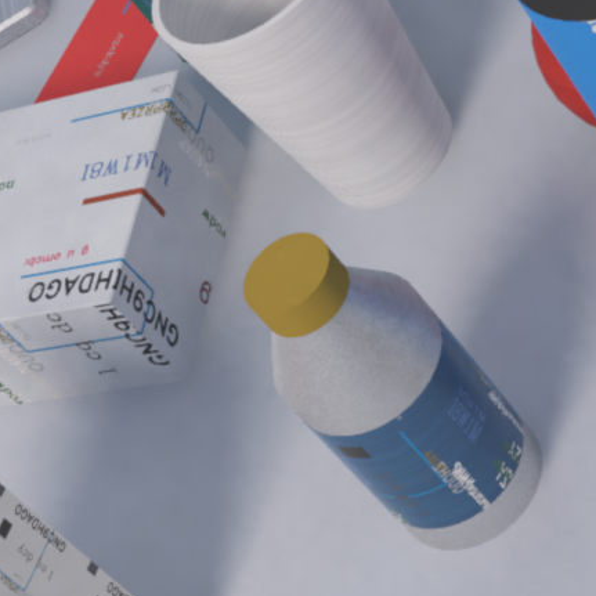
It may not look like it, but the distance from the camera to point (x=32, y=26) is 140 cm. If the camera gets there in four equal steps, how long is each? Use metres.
0.35 m
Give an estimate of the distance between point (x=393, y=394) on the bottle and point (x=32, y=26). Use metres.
0.589 m
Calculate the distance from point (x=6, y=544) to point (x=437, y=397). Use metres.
0.194 m
